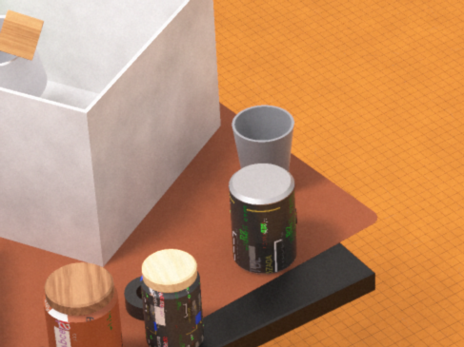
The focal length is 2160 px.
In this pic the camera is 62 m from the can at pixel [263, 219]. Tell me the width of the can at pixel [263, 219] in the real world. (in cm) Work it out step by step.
62 m can't be right, so I'll go by the picture.
Distance from the camera ~ 243.9 cm
Edges: (231, 220), (294, 218)
Span in pixels = sqrt((294 - 231)**2 + (220 - 218)**2) = 63 px
Real span = distance from the camera * span in pixels / focal length = 243.9 * 63 / 2160 = 7.1 cm
